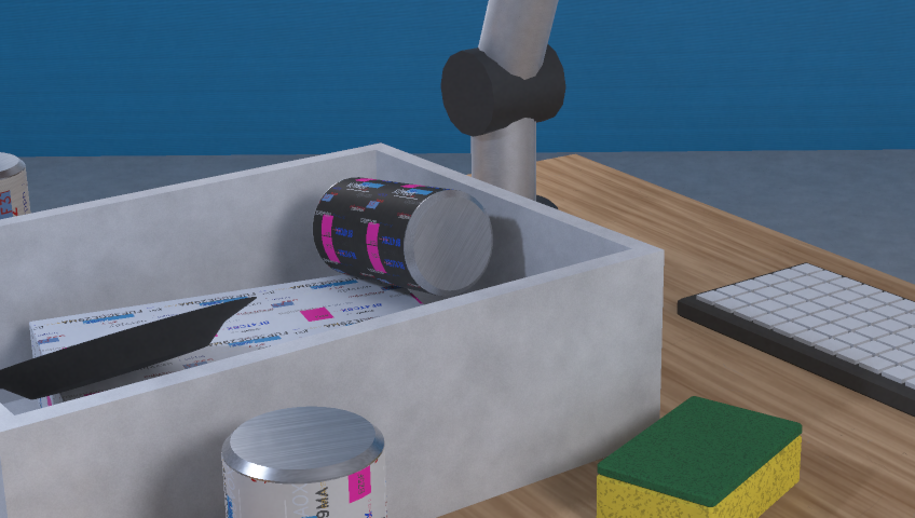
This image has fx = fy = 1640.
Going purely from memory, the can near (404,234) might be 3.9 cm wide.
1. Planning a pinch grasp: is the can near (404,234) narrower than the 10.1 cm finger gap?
yes
